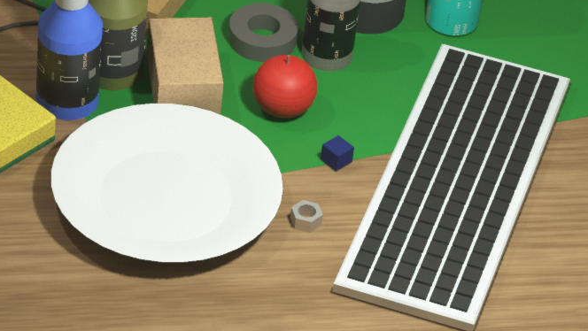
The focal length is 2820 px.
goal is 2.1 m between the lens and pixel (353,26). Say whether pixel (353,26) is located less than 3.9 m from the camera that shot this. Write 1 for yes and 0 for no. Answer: 1
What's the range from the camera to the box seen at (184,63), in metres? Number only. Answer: 2.6
